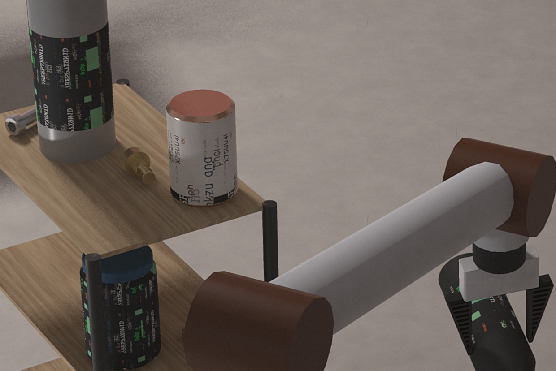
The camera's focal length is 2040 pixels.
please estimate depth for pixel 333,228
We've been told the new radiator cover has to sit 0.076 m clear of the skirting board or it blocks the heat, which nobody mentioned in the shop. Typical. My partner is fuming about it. approx. 3.26 m
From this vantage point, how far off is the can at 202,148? approx. 2.17 m
